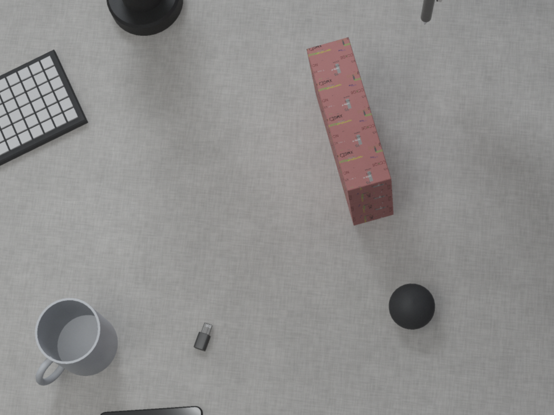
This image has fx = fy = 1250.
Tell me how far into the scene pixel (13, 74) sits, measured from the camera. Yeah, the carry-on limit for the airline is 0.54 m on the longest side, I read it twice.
1.89 m.
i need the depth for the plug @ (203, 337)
1.74 m.
